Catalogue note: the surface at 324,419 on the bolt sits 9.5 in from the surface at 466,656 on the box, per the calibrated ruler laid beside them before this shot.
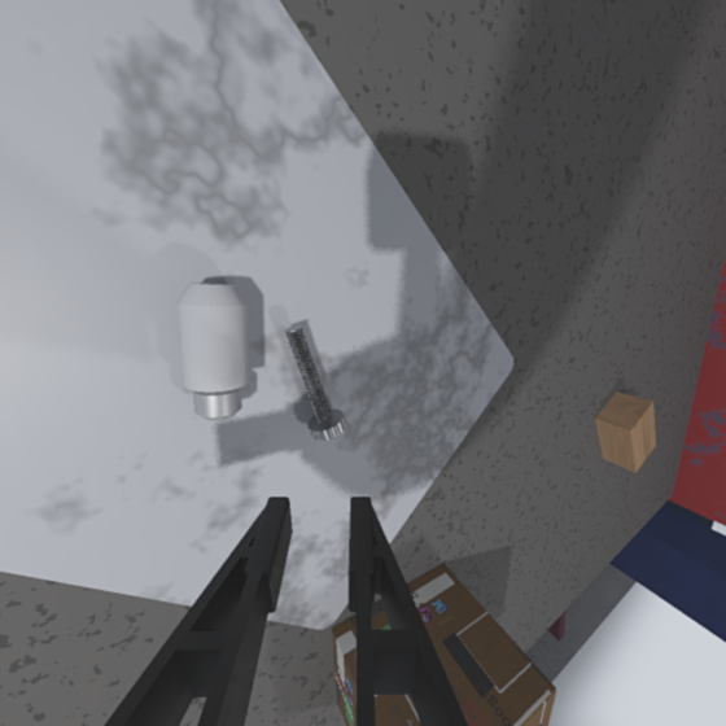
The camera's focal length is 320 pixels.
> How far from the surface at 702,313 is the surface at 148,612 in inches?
32.5
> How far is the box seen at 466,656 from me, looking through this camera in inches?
10.4
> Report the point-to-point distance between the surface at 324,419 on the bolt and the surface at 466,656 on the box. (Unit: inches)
9.5
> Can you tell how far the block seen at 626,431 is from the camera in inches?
16.3
